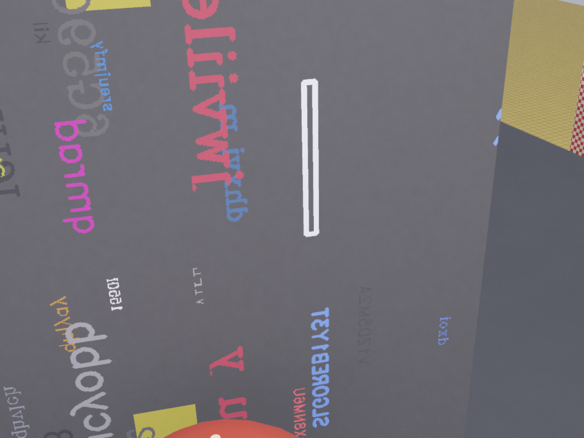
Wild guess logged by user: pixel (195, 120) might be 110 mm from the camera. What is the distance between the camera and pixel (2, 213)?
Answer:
about 202 mm
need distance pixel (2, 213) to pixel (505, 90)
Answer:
about 3654 mm
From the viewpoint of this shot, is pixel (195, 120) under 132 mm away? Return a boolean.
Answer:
false
